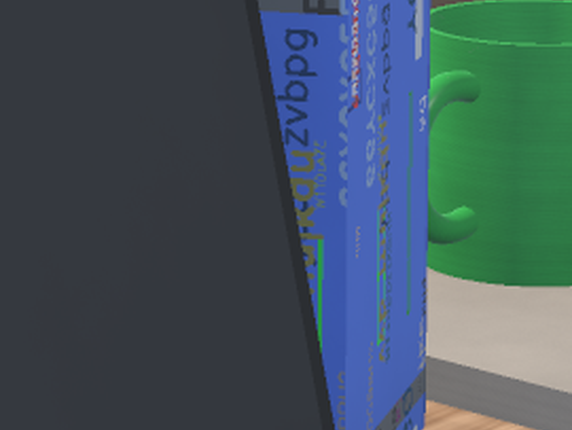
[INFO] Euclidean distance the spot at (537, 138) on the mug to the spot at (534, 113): 0.8 centimetres
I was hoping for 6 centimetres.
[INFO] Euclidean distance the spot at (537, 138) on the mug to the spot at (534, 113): 0.8 centimetres
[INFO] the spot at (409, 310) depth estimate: 85.5 centimetres
